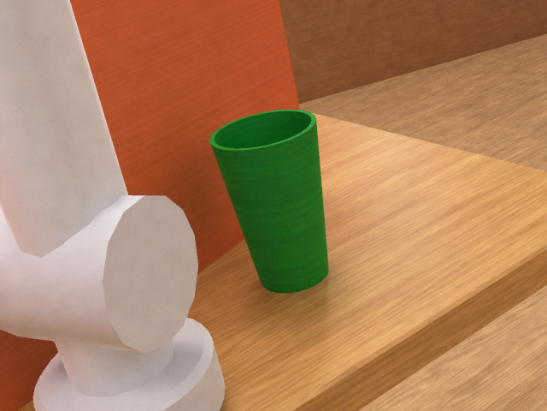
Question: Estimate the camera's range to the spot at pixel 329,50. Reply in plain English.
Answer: Approximately 326.7cm.

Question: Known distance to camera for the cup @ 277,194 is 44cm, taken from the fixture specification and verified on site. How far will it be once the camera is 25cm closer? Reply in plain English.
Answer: That comes to 19cm.

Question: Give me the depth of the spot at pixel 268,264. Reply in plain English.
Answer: That's 47cm.

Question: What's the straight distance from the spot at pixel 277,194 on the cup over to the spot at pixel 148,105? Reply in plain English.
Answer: 10.8cm

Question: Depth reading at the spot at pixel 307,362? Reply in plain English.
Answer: Depth: 40.8cm.

